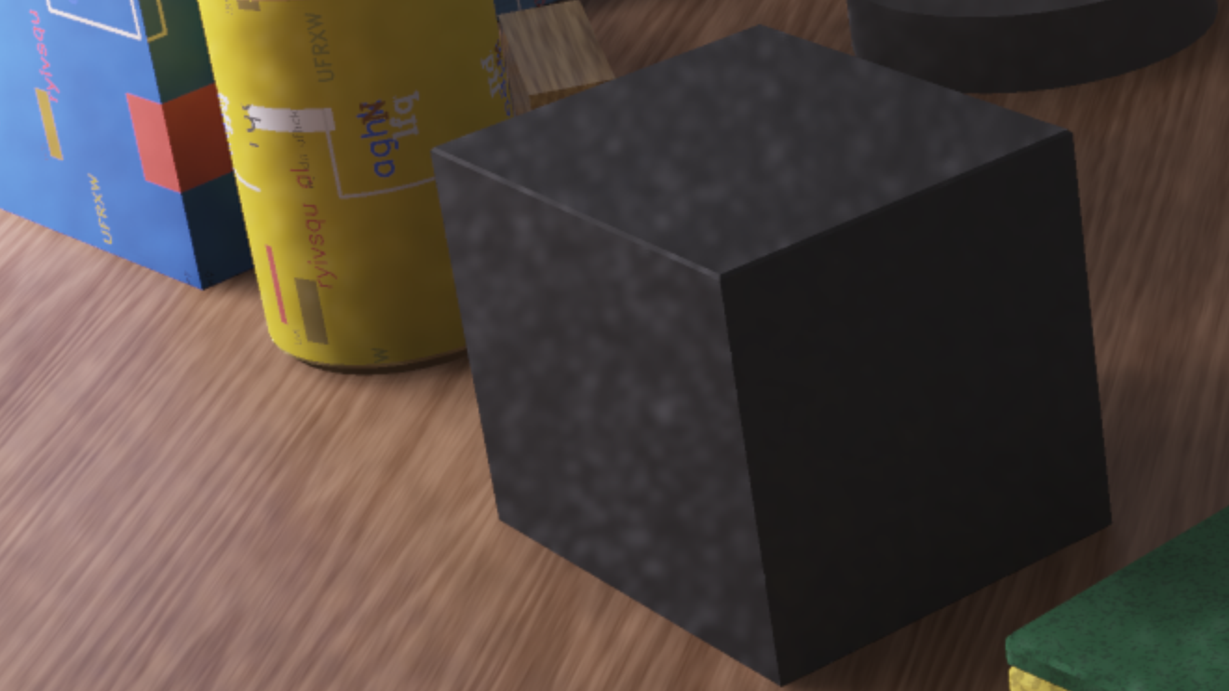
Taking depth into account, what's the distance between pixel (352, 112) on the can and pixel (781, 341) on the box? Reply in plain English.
Roughly 7.9 inches.
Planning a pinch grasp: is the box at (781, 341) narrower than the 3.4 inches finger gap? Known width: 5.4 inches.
nope
